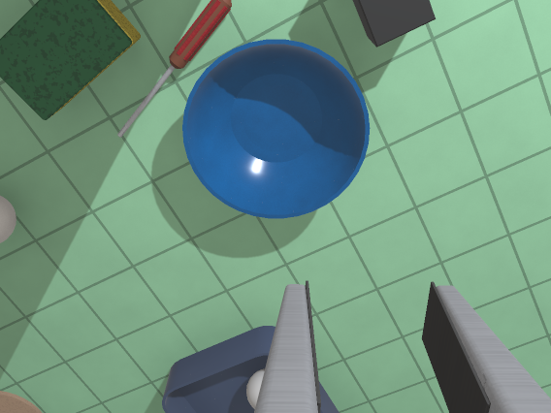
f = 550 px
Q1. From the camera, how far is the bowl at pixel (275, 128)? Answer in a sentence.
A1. The camera is separated from the bowl at pixel (275, 128) by 41.4cm.

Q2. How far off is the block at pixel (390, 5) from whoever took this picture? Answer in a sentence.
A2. Seen from the camera, the block at pixel (390, 5) lies at a depth of 33.7cm.

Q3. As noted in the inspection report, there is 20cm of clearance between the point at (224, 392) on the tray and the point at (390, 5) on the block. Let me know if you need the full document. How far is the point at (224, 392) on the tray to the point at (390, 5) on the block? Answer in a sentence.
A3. Taking depth into account, the point at (224, 392) on the tray and the point at (390, 5) on the block are 20cm apart.

